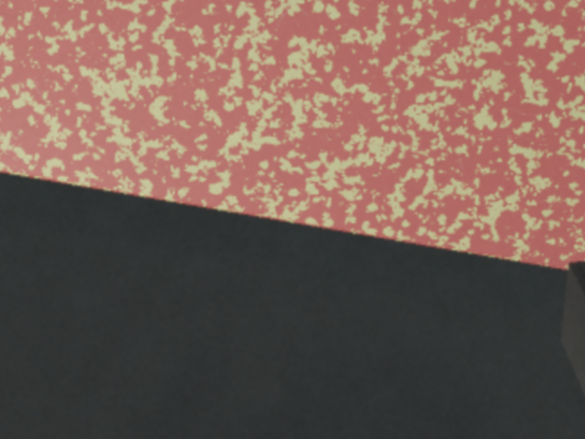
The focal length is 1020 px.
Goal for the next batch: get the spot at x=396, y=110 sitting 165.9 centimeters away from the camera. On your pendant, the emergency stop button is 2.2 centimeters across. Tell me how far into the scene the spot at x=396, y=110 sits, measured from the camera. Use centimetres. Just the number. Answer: 38.6
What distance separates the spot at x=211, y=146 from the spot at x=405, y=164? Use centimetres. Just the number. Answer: 7.6
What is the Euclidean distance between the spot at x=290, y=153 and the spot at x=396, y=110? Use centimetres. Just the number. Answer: 4.5
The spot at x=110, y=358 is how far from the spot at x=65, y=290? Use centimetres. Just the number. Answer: 9.7
